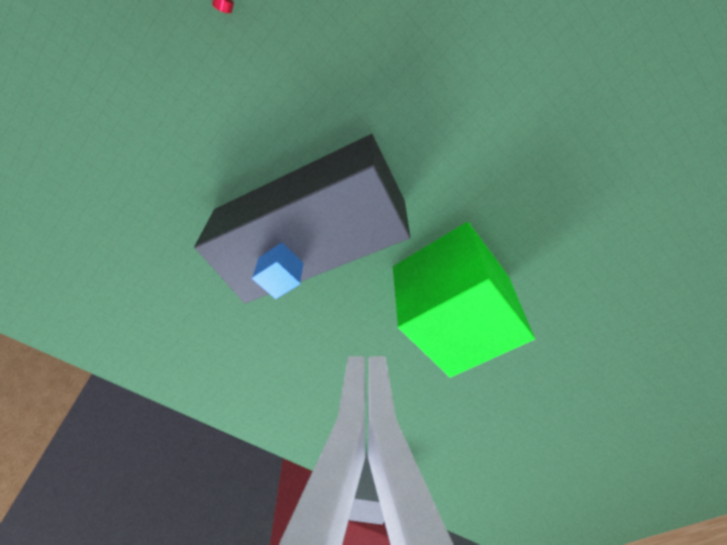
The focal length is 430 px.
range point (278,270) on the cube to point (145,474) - 233.6 cm.
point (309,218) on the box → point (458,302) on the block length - 9.7 cm.
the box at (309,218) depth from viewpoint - 23.3 cm.
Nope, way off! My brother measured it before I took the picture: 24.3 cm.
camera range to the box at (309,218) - 24.3 cm.
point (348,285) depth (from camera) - 33.4 cm.
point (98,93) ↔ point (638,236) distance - 36.1 cm.
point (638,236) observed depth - 30.7 cm.
